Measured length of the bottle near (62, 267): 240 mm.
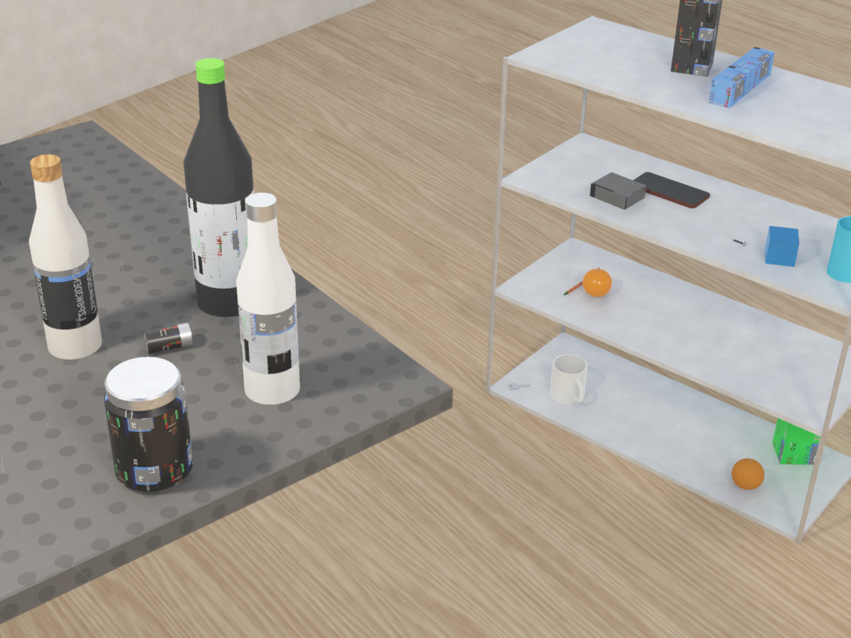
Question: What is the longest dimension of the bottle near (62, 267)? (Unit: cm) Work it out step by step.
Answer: Physical size ≈ 24.0 cm (from the question)
Answer: 24.0 cm
